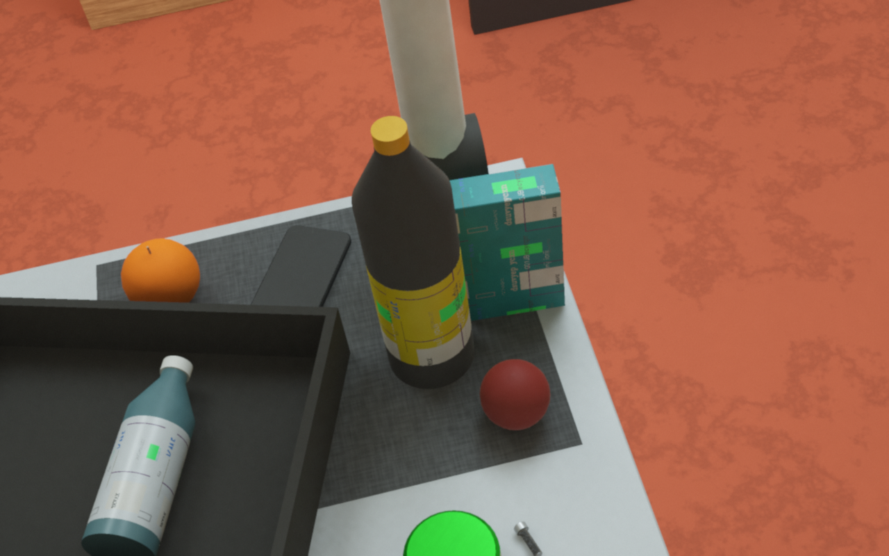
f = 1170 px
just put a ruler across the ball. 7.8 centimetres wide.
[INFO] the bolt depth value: 125.8 centimetres
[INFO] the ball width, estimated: 7.8 centimetres
